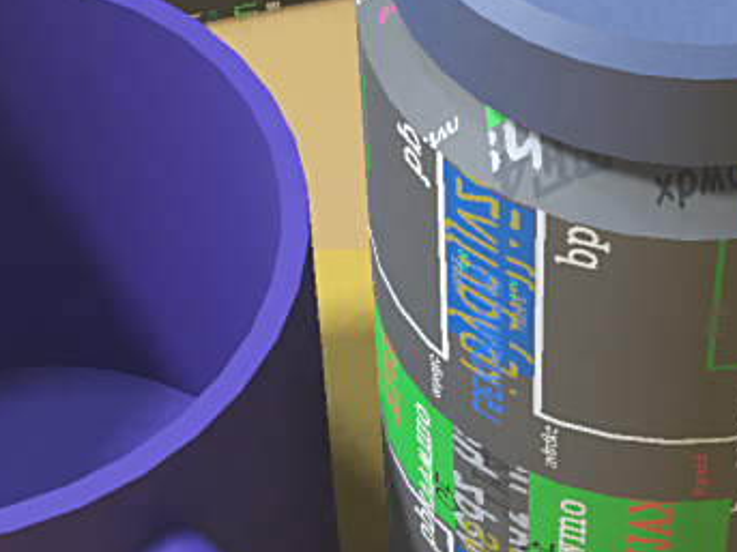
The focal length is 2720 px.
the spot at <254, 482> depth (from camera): 30 cm
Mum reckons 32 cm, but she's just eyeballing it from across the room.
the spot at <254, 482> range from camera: 30 cm
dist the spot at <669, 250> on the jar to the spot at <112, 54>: 11 cm
